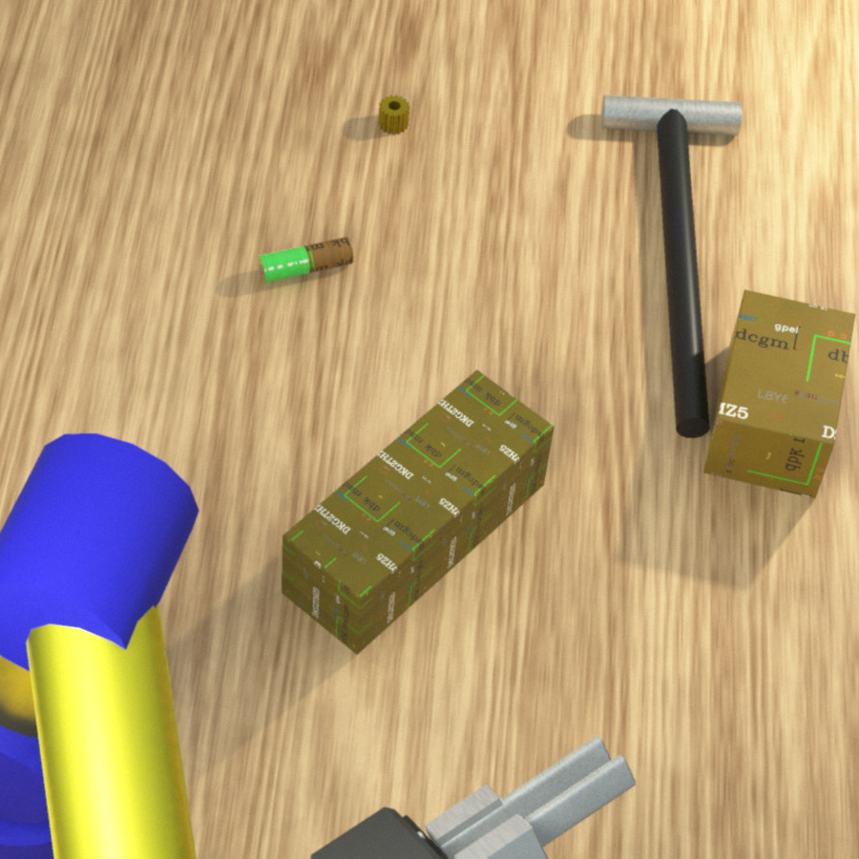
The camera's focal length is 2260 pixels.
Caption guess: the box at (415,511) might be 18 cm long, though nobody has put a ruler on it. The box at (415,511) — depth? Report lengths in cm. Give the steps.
True span: about 20.9 cm
Edges: (303, 610), (526, 407)
Span in pixels = sqrt((526 - 303)^2 + (610 - 407)^2) = 302 px
Depth = focal length * true span / span in pixels = 2260 * 20.9 / 302 = 156.4 cm
